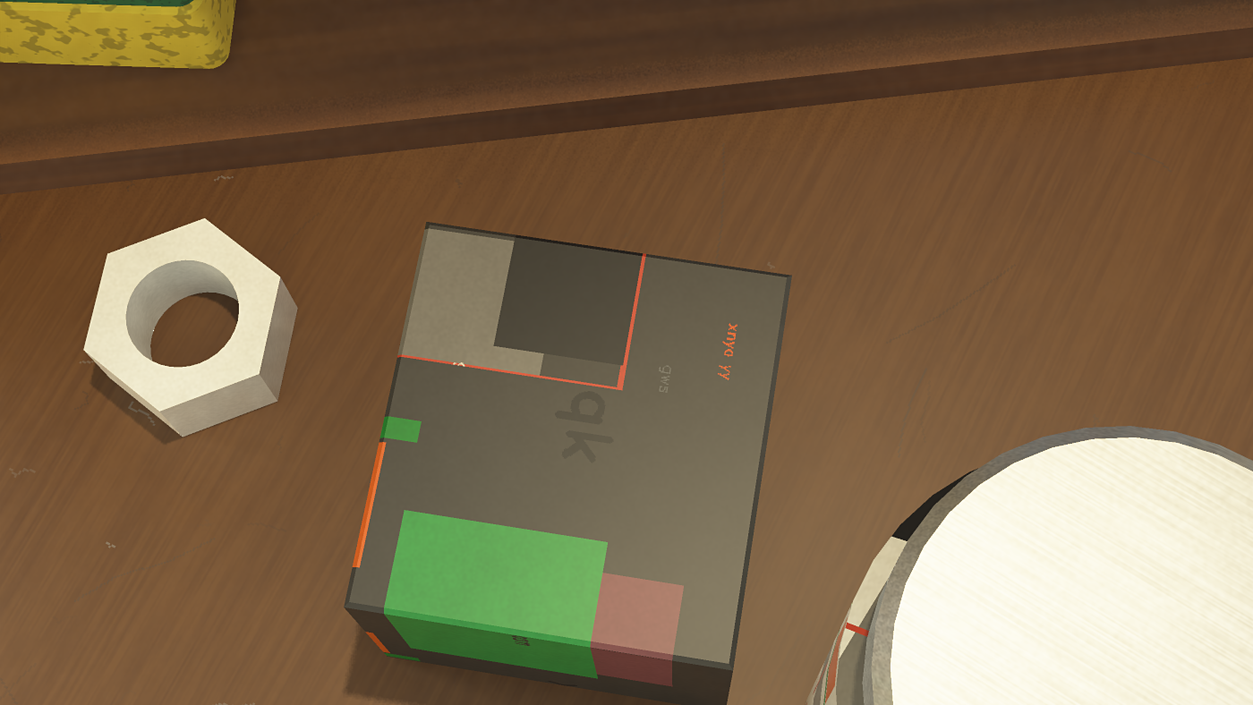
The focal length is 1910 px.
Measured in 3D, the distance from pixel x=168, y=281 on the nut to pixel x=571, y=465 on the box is 3.8 in.
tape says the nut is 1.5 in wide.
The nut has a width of 1.5 in.
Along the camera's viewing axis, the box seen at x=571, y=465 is 11.3 in out.
